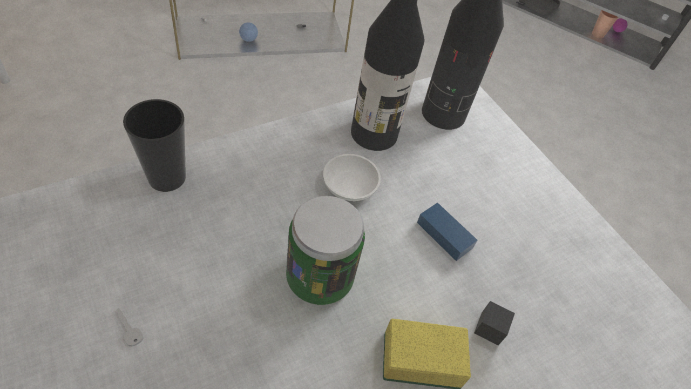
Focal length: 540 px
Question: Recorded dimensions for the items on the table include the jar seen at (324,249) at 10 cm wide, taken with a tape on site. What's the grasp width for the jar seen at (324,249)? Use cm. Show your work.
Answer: Physical size = 10.0 cm (your figure)
No estimate is needed, so the answer is 10.0 cm.
